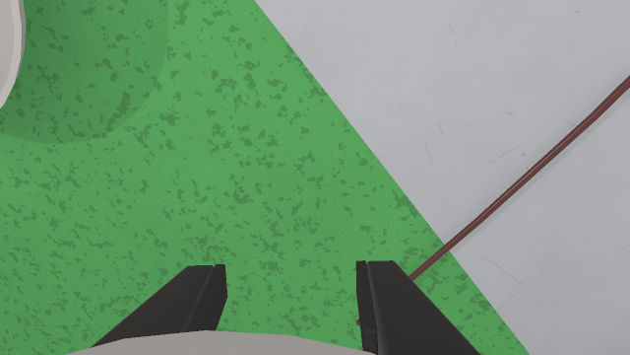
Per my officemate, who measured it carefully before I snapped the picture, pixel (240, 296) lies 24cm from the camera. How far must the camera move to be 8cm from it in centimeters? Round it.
16cm

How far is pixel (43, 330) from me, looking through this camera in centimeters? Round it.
27cm

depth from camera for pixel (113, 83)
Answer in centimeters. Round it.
20cm

